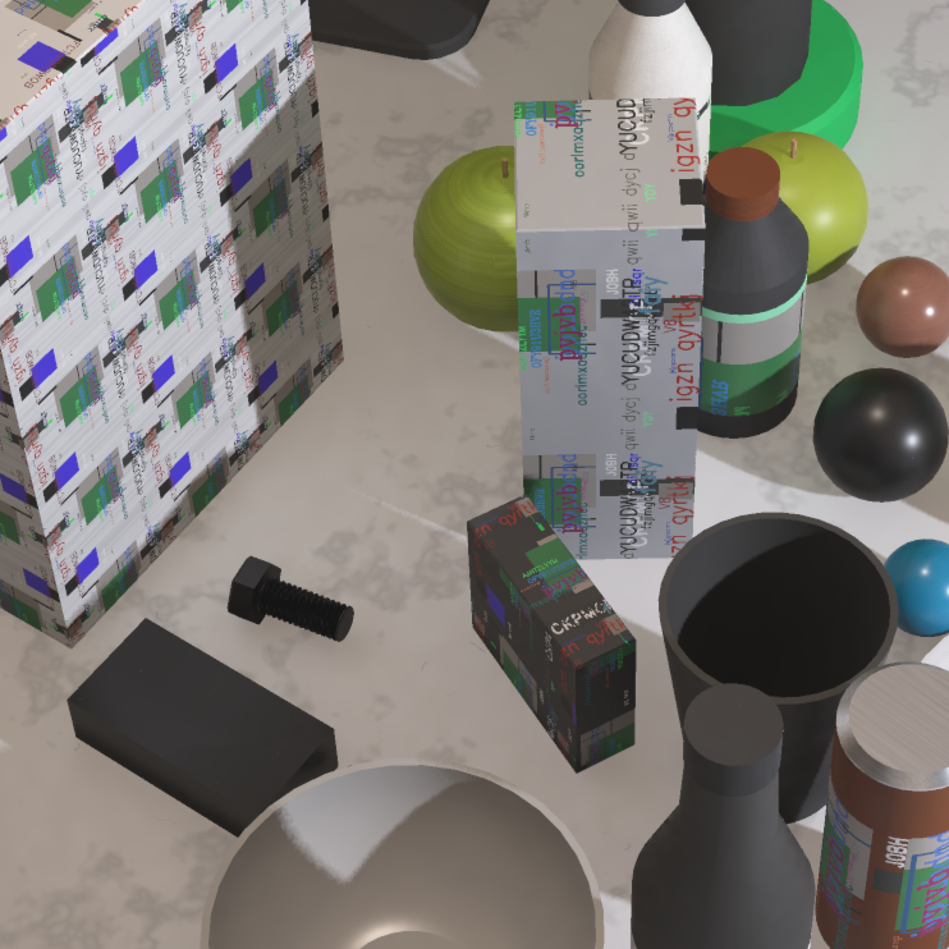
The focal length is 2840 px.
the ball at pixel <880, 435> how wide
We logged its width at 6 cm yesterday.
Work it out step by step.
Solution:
Actual size = 6.0 cm (your figure)
No estimate is needed, so the answer is 6.0 cm.
